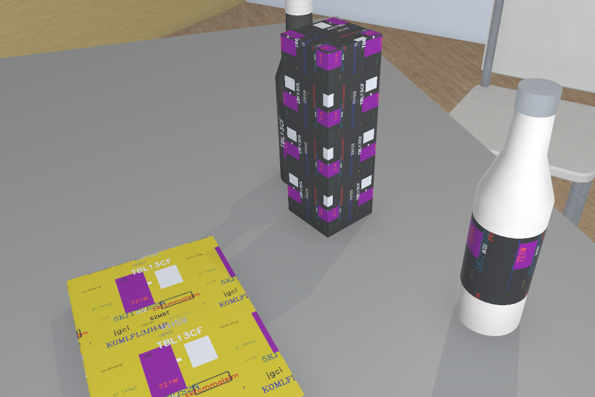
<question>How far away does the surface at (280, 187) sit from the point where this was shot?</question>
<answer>71.8cm</answer>
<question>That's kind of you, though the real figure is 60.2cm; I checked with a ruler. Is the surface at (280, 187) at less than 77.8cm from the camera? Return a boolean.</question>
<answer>true</answer>
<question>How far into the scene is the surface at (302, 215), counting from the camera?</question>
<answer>55.1cm</answer>
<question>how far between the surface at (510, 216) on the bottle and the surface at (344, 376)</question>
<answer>16.1cm</answer>
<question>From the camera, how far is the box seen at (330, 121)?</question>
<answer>46.1cm</answer>
